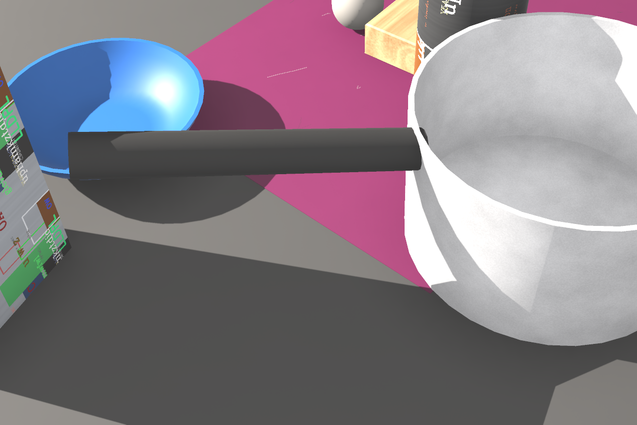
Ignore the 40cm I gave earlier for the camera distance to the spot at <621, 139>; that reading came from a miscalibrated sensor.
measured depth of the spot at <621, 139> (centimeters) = 50.7
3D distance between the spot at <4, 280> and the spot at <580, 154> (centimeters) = 35.6
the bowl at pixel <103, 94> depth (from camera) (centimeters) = 57.4
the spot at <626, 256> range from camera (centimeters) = 37.2
